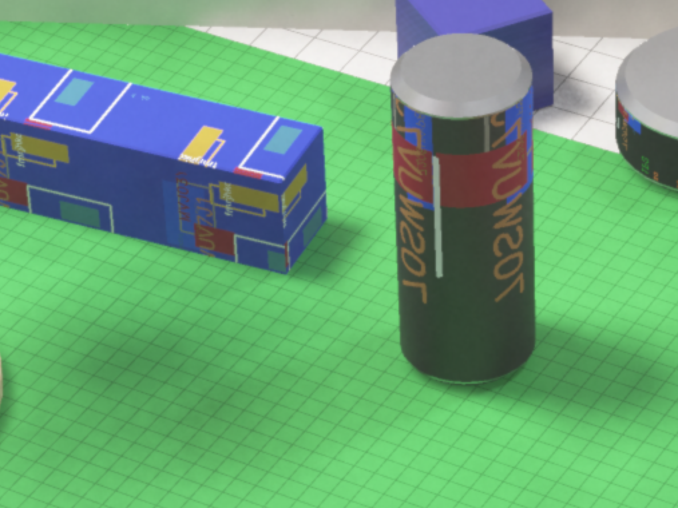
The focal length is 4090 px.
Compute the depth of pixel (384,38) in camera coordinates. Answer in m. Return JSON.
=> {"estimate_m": 1.77}
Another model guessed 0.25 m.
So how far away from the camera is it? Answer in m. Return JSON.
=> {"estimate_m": 1.77}
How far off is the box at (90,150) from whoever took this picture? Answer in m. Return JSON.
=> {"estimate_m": 1.65}
